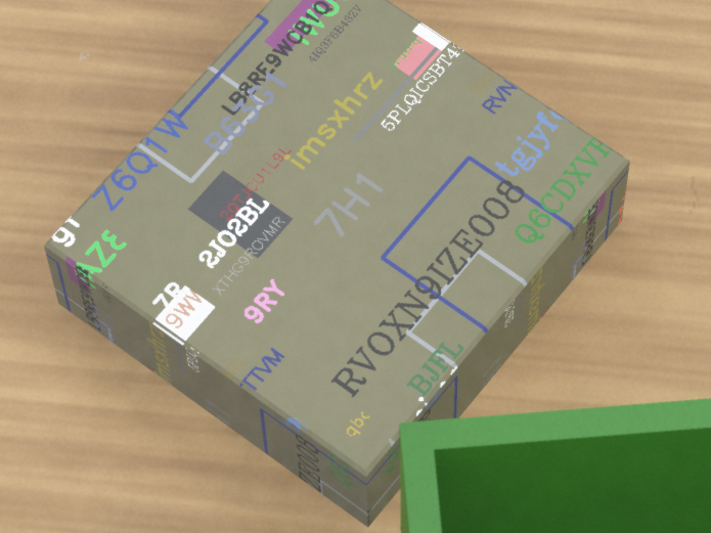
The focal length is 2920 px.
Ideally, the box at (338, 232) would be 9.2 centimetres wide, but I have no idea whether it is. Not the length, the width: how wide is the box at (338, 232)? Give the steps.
Distance ≈ 57.0 cm
Edge pixels: (181, 97), (502, 363)
Apparent size = √((502 - 181)² + (363 - 97)²) = 417 px
Actual size = distance · apparent size / focal length = 57.0 · 417 / 2920 = 8.1 cm
